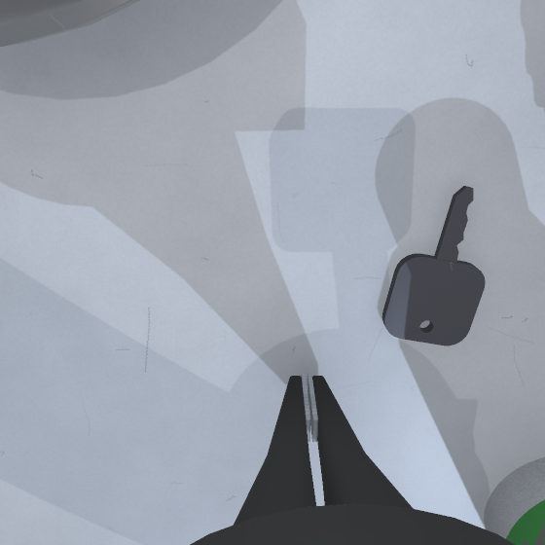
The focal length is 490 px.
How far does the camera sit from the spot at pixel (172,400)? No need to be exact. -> About 6 in.
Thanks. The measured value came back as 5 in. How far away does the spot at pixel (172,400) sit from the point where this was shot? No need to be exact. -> The camera is 5 in from the spot at pixel (172,400).
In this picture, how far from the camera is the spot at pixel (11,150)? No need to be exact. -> Depth: 4 in.
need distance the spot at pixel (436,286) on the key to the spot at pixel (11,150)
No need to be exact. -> I get 4 in.
